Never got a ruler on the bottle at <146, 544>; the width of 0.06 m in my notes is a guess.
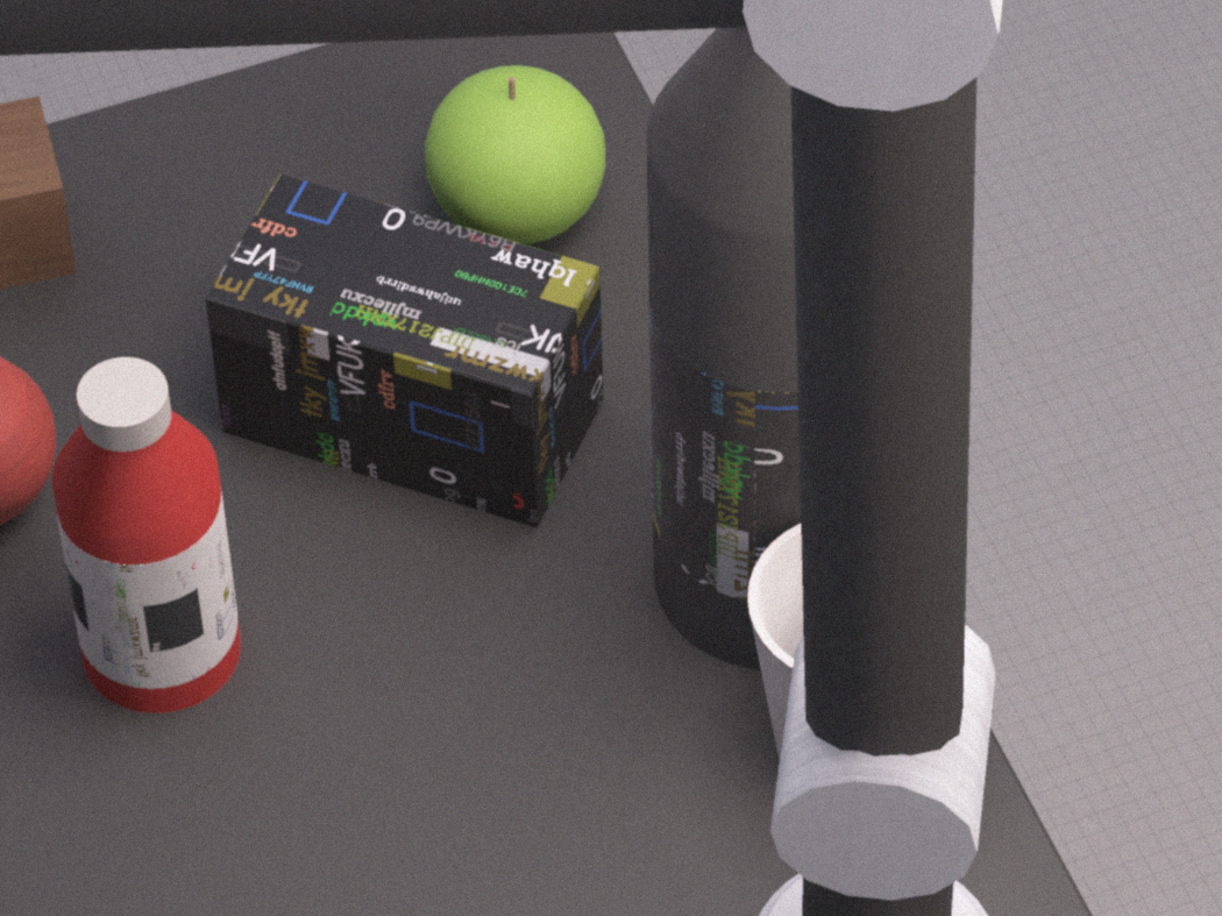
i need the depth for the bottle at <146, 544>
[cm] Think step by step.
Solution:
True span: about 5.5 cm
Endpoints: (63, 547), (225, 522)
Span in the image = sqrt((225 - 63)^2 + (547 - 522)^2) = 164 px
Focal length: about 4720 px
Distance from the camera = focal length * true span / span in the image = 4720 * 5.5 / 164 = 158.3 cm
